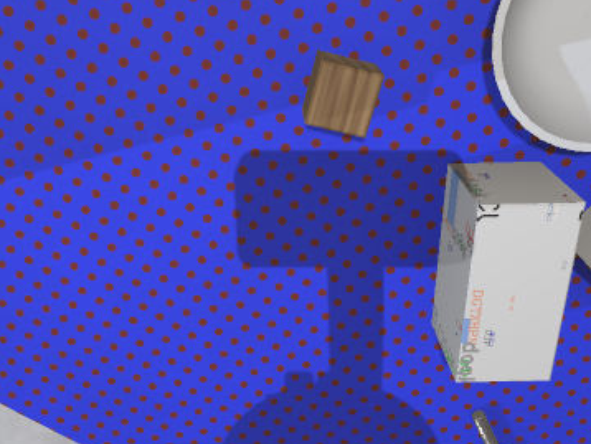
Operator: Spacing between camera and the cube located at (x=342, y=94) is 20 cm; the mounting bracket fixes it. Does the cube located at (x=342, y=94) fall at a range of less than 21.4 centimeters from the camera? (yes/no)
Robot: Yes
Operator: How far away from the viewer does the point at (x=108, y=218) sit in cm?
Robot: 23 centimeters
